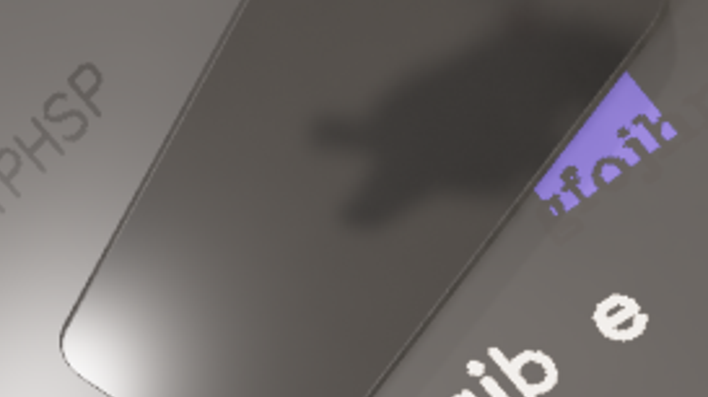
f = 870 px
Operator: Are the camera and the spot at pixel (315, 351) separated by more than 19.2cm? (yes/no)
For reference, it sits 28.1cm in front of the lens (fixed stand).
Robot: Yes.
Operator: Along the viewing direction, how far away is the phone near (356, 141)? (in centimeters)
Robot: 26.2
